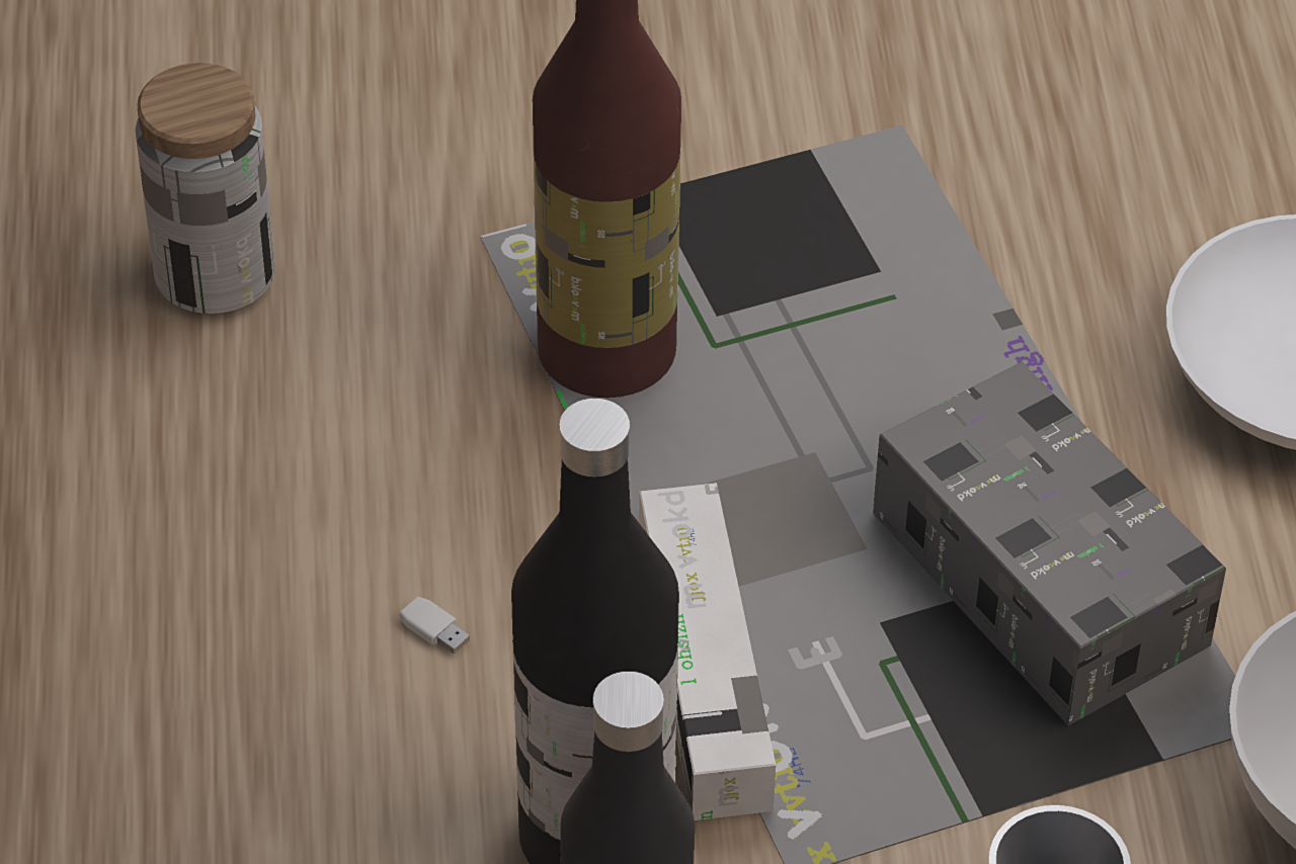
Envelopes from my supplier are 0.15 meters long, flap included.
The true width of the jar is 0.07 meters.
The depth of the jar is 1.96 meters.
